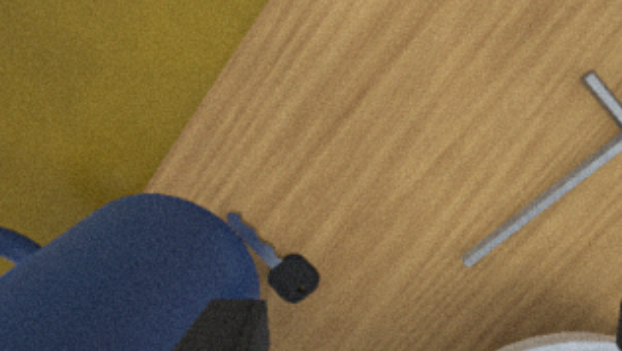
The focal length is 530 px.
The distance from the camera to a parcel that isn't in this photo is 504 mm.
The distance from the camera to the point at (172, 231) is 203 mm.
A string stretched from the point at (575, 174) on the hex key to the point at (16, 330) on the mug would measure 179 mm.
